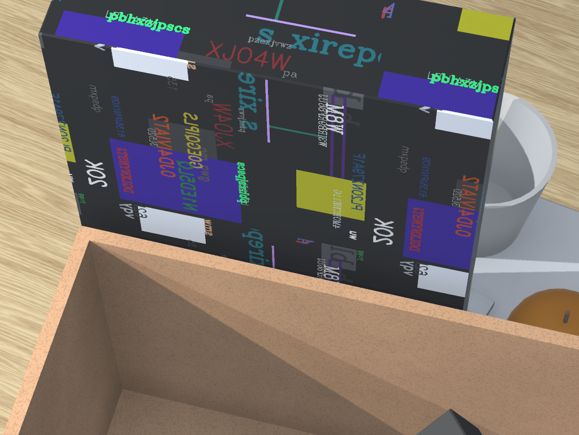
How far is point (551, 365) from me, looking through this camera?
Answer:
809 millimetres
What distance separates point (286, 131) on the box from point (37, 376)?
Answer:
166 millimetres
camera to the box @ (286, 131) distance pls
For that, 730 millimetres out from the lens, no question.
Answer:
730 millimetres
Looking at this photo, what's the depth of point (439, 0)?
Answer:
2102 millimetres
